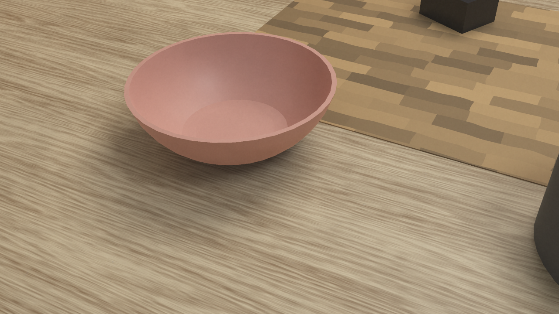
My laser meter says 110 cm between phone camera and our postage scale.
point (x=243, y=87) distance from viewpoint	41 cm
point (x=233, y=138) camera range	37 cm
